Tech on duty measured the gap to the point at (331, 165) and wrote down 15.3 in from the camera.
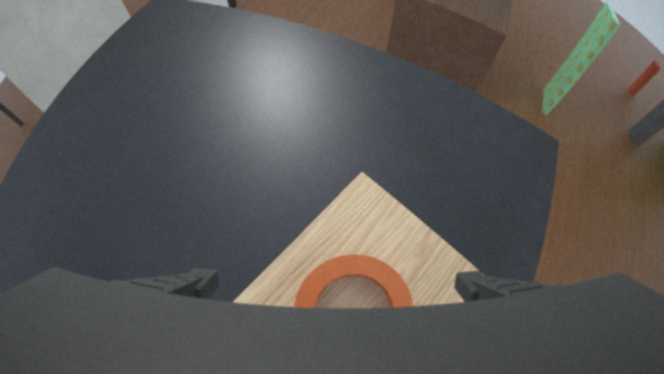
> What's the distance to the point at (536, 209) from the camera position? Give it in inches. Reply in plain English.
It's 14.2 in away.
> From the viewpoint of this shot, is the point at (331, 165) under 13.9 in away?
no
